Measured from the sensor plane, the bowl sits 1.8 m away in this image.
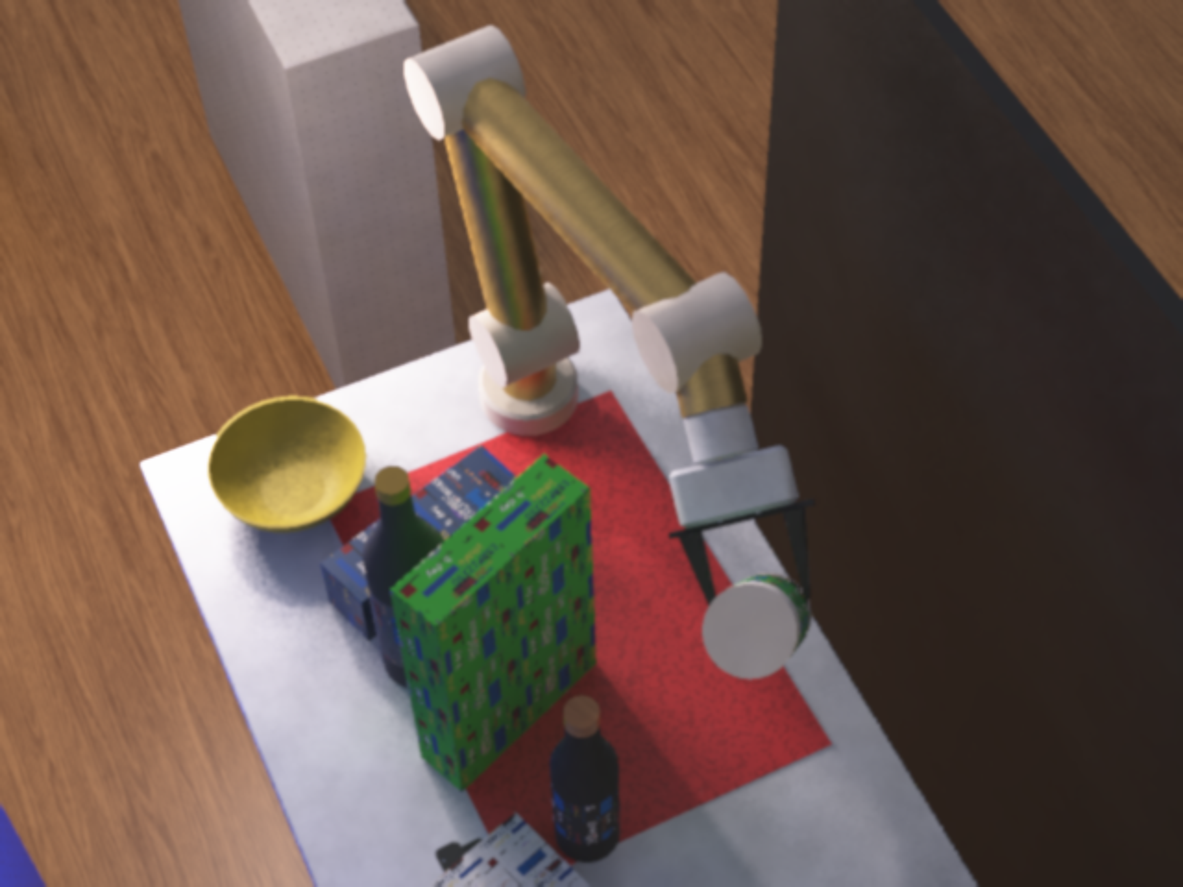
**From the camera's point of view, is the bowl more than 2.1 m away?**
nope

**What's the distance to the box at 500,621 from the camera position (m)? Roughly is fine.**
1.5 m

